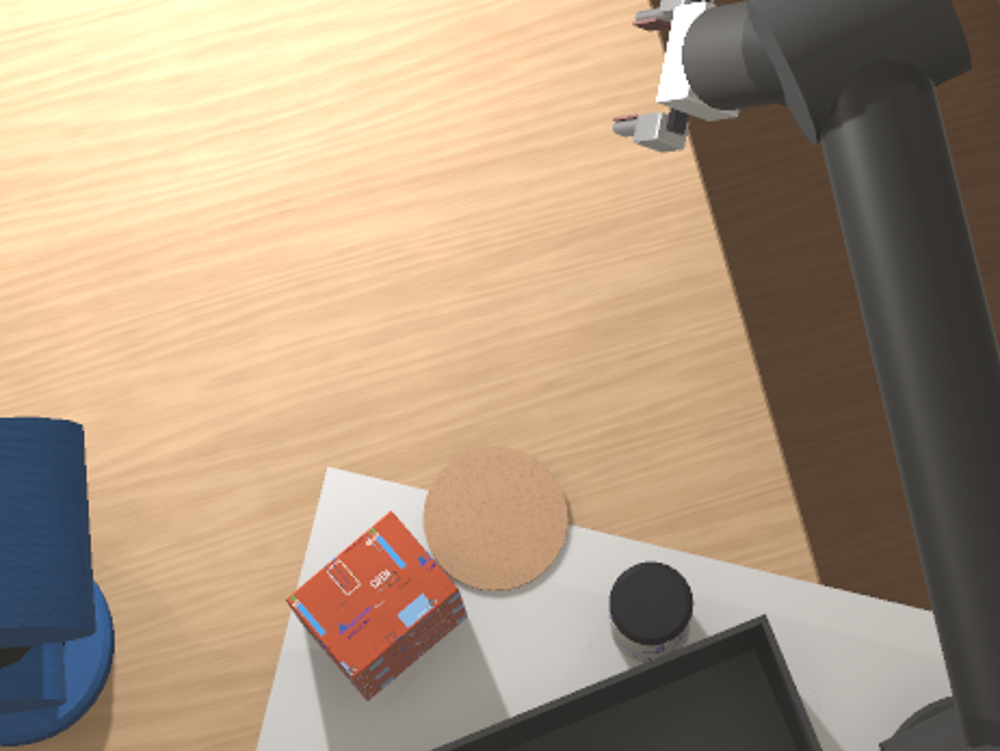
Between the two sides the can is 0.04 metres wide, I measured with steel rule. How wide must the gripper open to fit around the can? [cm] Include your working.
True size = 4.0 cm (your figure)
No estimate is needed, so the answer is 4.0 cm.
